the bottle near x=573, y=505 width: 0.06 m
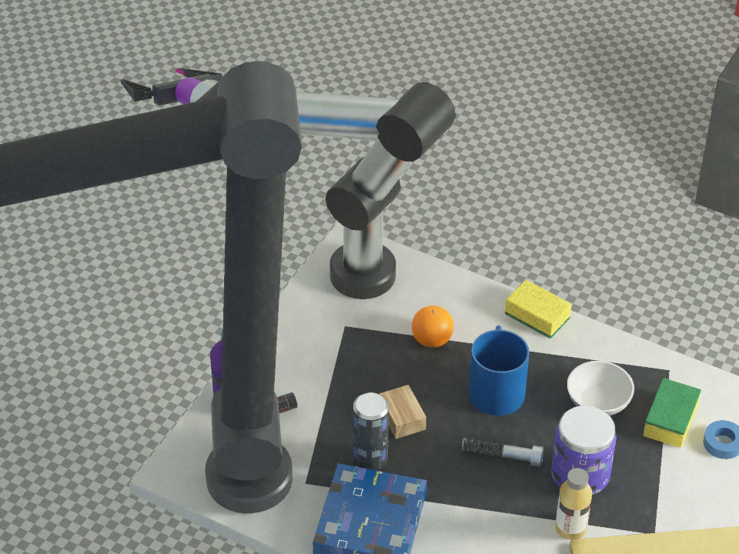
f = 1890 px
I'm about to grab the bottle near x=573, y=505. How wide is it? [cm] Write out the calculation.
Actual size ≈ 6.0 cm, as given
No estimate is needed, so the answer is 6.0 cm.
